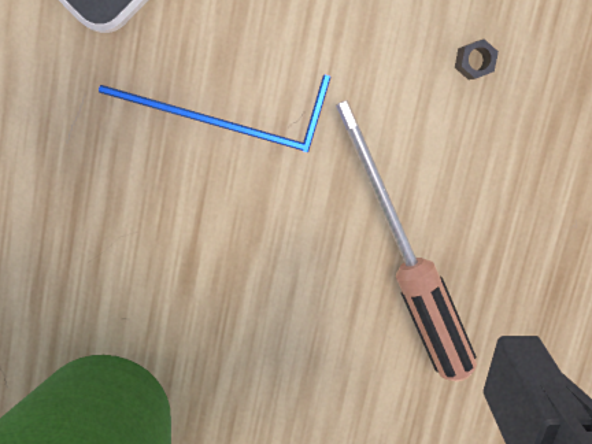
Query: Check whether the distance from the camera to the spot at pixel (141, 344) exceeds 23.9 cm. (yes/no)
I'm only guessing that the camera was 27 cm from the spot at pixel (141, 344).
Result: No.
